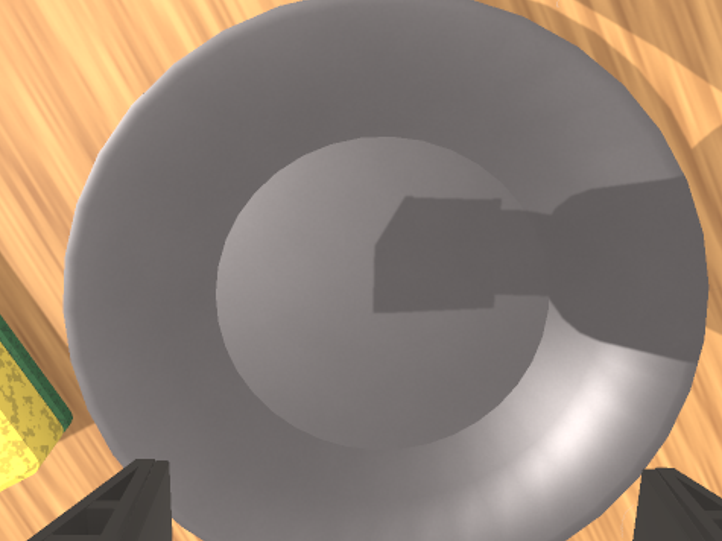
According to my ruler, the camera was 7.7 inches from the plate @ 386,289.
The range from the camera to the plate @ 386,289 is 7.7 inches.
